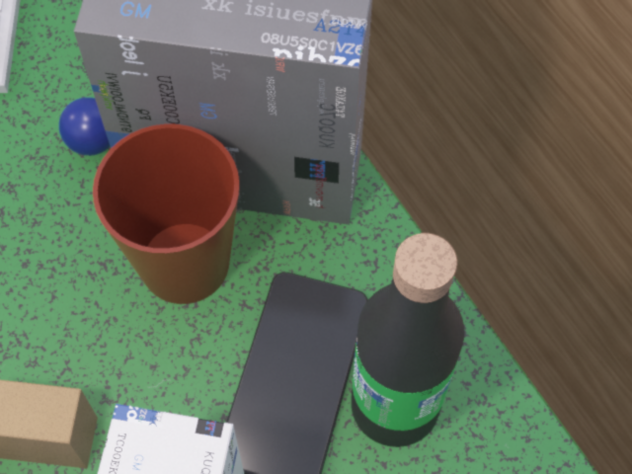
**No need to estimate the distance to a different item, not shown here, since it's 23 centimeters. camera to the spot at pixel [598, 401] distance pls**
Seen from the camera, the spot at pixel [598, 401] lies at a depth of 154.3 centimeters.

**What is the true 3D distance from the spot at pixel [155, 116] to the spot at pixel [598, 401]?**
The 3D distance between the spot at pixel [155, 116] and the spot at pixel [598, 401] comes to 99.4 centimeters.

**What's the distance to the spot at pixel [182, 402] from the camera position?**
In camera coordinates, the spot at pixel [182, 402] has a depth of 76.7 centimeters.

